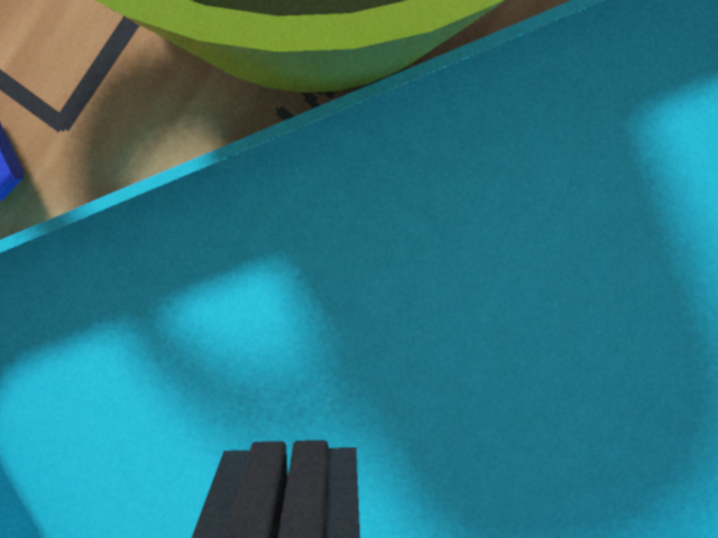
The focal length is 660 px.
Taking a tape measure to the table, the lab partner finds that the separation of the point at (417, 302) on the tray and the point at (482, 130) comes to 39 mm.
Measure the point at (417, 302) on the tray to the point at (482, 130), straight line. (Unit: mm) Using the given value, 39 mm.
